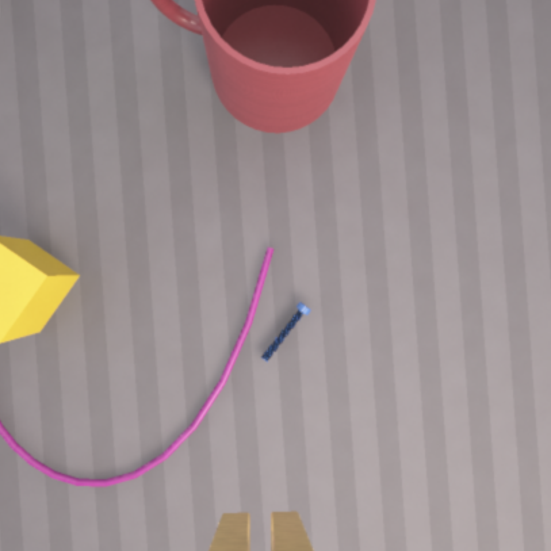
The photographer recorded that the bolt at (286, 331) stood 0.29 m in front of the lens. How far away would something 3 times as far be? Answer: 0.87 m
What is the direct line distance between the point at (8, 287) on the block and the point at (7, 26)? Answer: 0.138 m
